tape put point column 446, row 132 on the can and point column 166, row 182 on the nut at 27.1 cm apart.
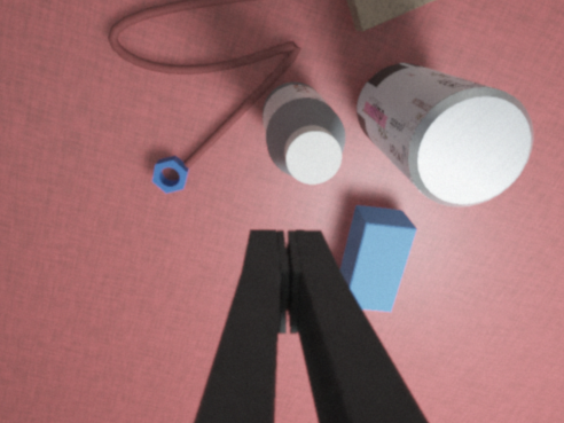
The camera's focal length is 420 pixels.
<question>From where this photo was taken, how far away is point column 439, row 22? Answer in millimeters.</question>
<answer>about 384 millimeters</answer>
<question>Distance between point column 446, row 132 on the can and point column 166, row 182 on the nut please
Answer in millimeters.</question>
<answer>271 millimeters</answer>
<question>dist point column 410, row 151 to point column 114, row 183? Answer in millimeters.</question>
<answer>about 301 millimeters</answer>
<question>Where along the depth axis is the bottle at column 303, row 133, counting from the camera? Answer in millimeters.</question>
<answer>about 278 millimeters</answer>
